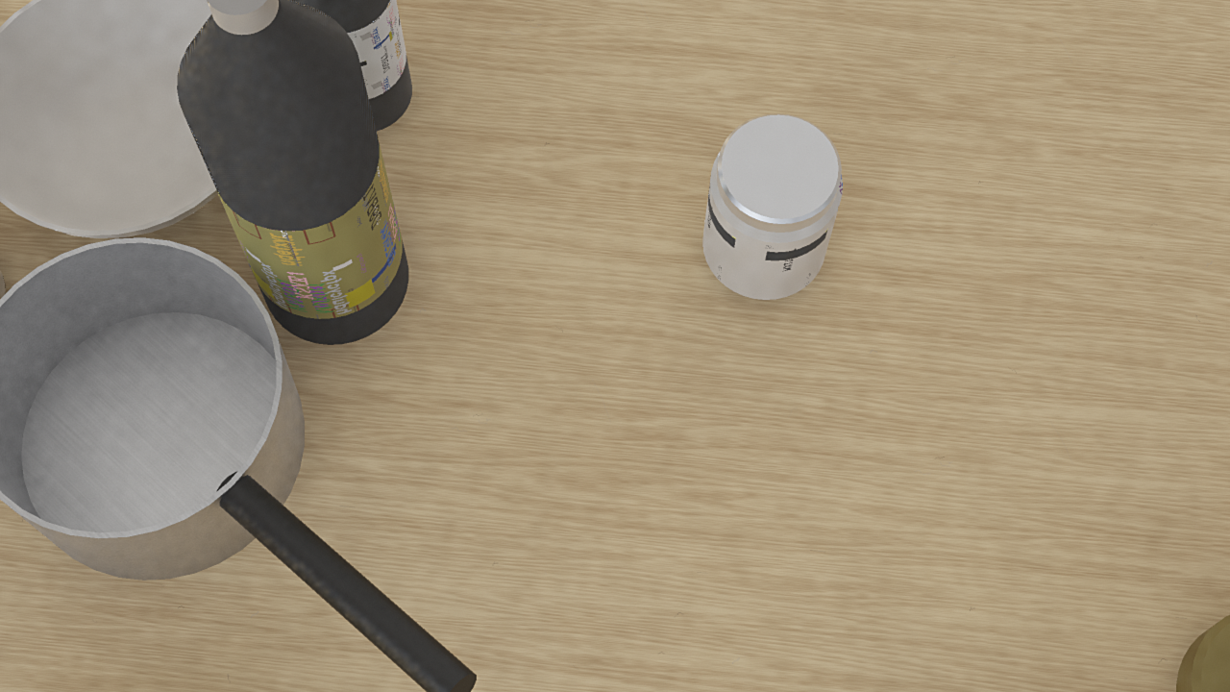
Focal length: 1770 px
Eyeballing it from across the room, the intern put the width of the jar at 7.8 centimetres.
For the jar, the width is 7.1 centimetres.
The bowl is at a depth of 110 centimetres.
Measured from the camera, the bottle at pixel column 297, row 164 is 84.4 centimetres away.
